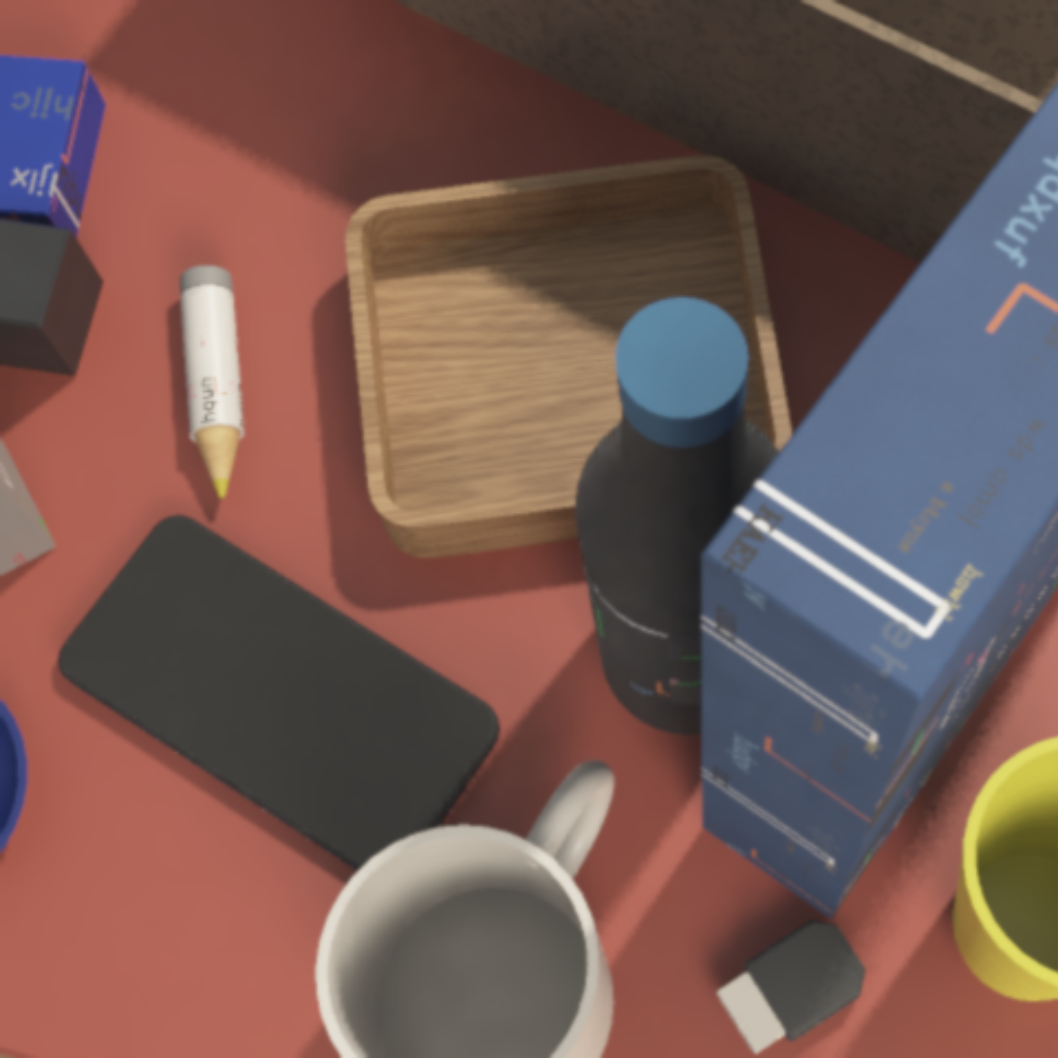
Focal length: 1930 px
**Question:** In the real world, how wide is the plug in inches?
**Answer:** About 1.1 inches

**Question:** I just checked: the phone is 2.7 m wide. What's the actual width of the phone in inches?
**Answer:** That 2.7 m doesn't fit this picture. I'd estimate 2.7 inches.

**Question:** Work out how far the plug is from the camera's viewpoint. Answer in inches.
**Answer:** About 23.6 inches

